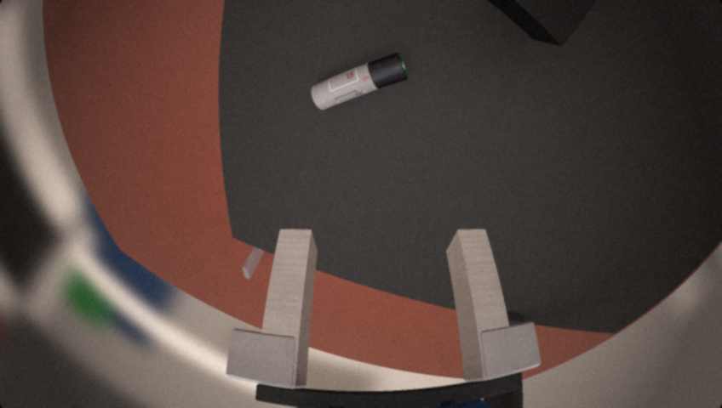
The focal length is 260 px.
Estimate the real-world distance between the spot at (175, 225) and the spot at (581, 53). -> 303 centimeters
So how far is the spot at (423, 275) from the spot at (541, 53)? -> 28 centimeters
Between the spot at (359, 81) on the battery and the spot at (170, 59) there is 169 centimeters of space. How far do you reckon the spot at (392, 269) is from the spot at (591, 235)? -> 27 centimeters
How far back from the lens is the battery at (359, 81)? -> 16 centimeters
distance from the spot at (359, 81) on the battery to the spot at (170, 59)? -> 169 centimeters
